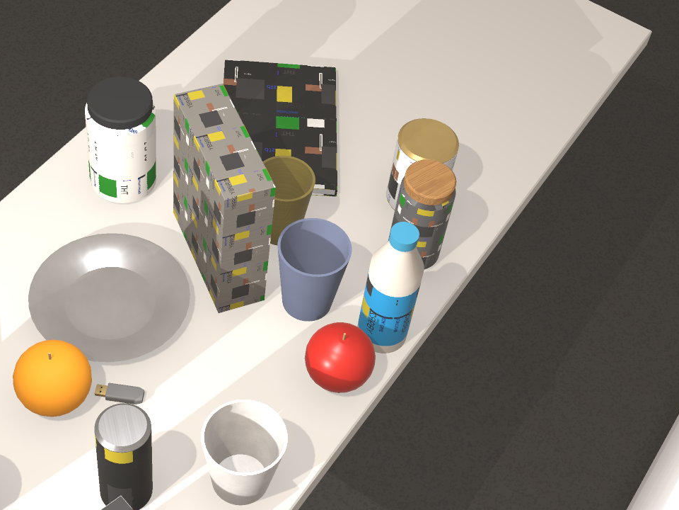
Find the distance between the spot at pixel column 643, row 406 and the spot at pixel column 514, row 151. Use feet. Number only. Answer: 2.4
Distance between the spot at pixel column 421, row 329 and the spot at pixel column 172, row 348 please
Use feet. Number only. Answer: 0.9
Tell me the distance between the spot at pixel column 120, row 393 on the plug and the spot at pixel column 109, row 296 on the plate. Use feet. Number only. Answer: 0.4
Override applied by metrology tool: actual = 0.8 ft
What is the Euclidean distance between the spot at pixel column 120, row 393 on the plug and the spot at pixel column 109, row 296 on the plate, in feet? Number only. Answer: 0.8
